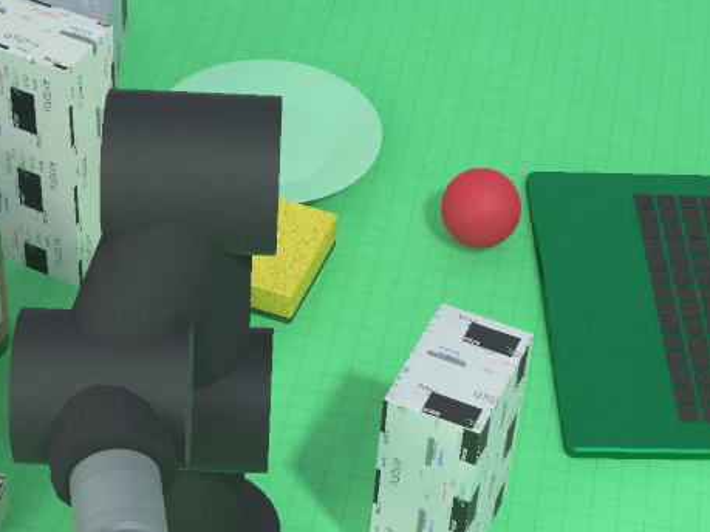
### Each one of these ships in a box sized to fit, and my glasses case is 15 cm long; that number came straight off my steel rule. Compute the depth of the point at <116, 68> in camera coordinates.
about 173.1 cm

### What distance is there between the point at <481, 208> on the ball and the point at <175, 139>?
about 49.8 cm

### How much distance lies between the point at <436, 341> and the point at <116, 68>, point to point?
about 56.9 cm

